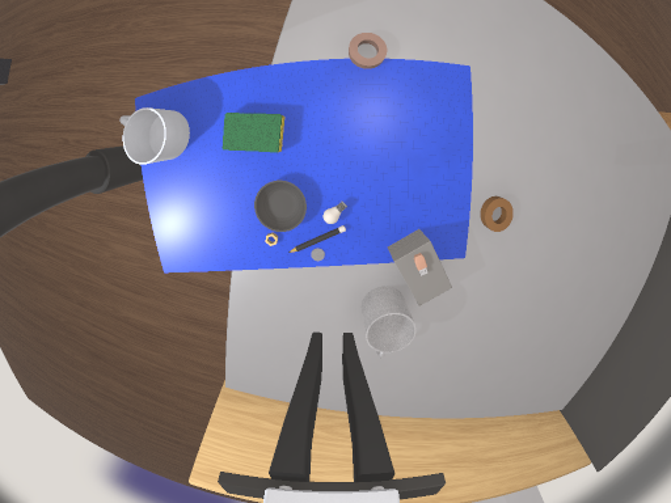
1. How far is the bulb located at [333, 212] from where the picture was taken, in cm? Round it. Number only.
45
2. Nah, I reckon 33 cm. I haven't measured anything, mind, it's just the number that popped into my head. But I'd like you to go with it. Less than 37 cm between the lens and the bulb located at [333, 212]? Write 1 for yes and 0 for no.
0
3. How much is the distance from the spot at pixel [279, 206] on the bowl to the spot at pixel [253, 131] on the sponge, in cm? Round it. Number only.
13
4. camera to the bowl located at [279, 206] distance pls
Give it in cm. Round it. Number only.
46
